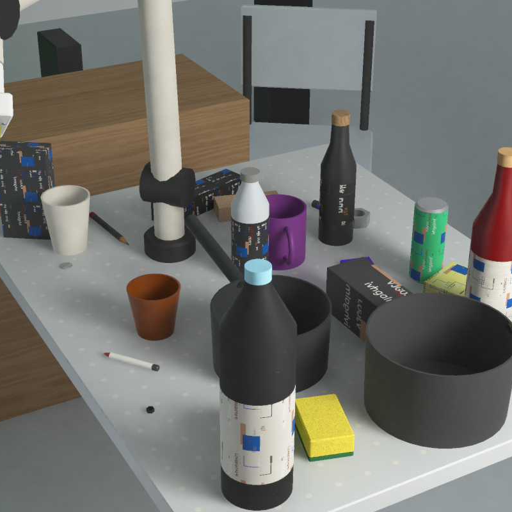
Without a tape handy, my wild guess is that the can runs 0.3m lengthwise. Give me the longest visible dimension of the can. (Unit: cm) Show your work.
Depth: about 175.0 cm
Endpoints: (425, 280), (432, 197)
Span in pixels = sqrt((432 - 425)^2 + (280 - 197)^2) = 83 px
Focal length: about 1100 px
Real span = depth * span in pixels / focal length = 175.0 * 83 / 1100 = 13.2 cm
